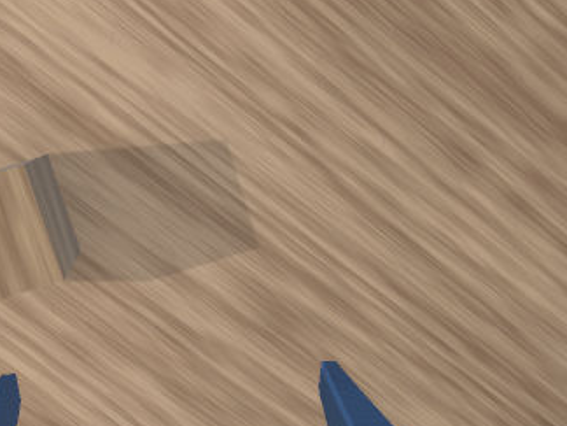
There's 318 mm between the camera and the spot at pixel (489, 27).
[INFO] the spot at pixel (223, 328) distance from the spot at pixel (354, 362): 71 mm.
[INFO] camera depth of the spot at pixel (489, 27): 318 mm.
